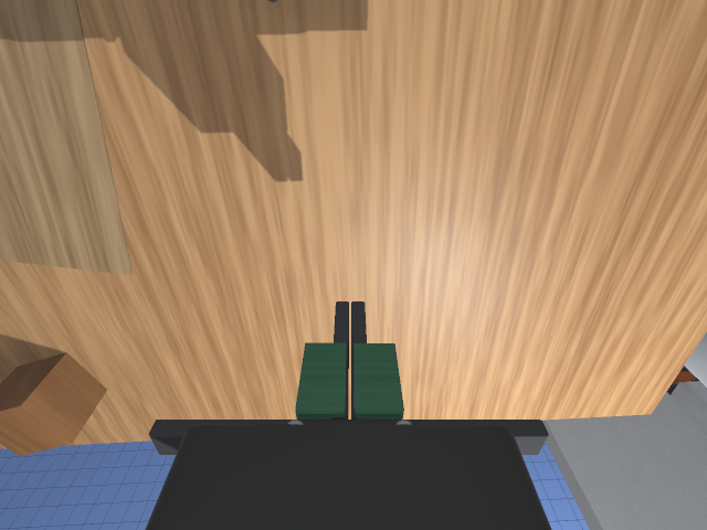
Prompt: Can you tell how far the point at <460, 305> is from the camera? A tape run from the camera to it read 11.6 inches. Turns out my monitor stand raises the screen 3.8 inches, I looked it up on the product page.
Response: 11.6 inches

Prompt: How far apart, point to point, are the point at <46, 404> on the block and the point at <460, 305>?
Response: 13.4 inches

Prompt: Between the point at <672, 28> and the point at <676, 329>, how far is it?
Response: 9.9 inches

